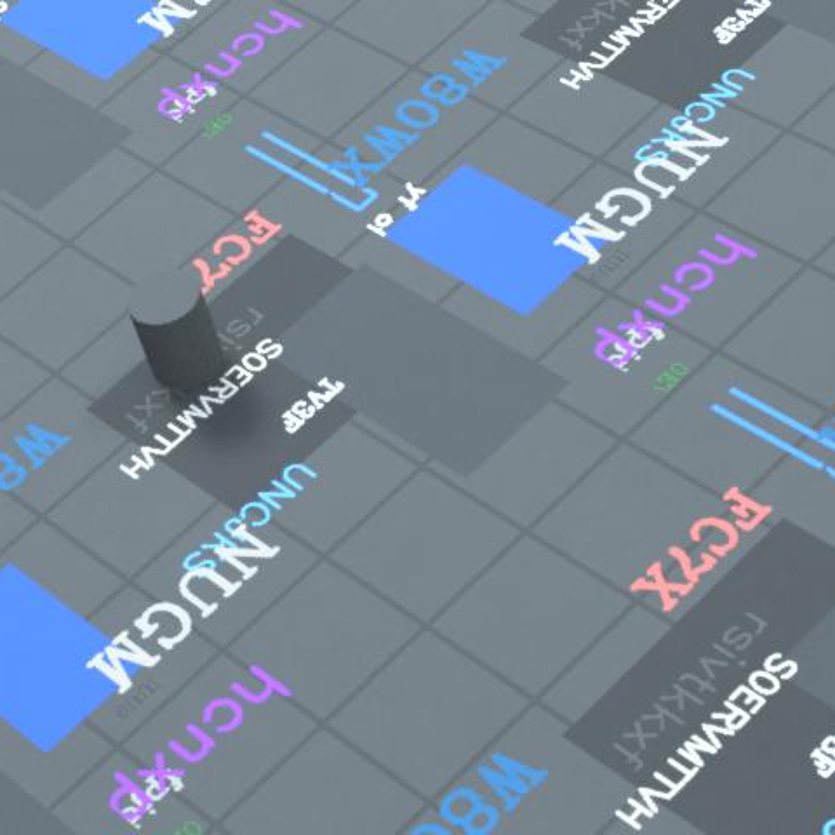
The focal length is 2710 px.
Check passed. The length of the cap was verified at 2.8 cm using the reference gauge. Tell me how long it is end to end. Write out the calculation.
True size = 2.8 cm (your figure)
Answer: 2.8 cm
